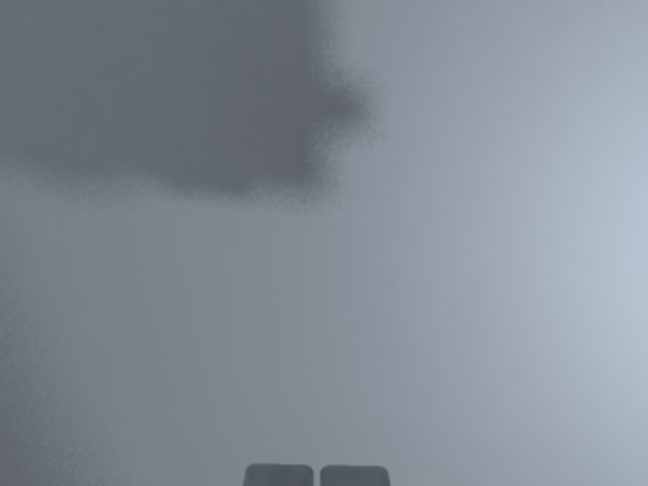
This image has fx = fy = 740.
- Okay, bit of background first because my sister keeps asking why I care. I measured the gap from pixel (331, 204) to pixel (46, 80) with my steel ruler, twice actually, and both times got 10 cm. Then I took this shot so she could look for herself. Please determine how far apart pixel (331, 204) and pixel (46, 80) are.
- 10 cm
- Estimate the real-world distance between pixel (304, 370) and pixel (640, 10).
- 14.8 cm
